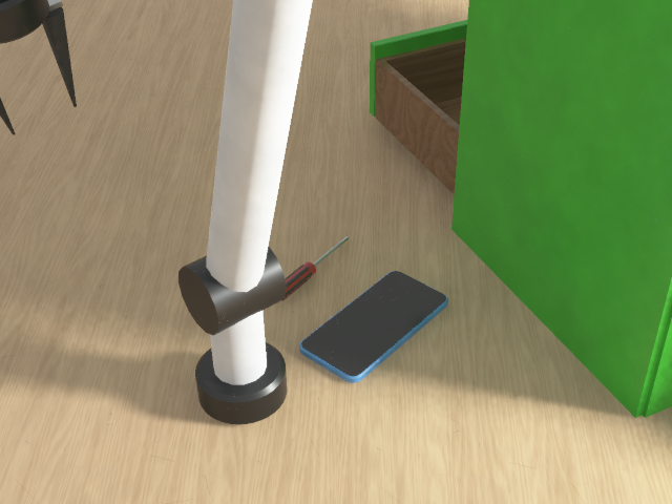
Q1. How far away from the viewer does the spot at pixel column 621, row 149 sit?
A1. 0.757m

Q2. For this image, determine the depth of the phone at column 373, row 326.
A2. 0.924m

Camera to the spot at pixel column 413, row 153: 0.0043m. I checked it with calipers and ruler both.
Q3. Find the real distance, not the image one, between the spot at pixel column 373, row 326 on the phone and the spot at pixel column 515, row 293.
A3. 0.151m

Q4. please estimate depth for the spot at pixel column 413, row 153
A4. 0.0043m can't be right. It looks like about 1.143m.

